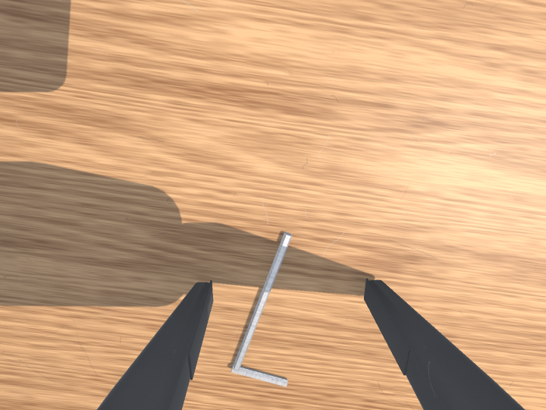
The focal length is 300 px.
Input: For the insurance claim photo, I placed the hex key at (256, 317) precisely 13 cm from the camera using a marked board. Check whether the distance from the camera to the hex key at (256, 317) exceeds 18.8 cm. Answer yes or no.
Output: no
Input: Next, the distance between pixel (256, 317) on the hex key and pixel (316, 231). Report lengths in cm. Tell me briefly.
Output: I get 4.6 cm.
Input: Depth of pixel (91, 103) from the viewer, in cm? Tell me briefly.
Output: The camera is 10.7 cm from pixel (91, 103).
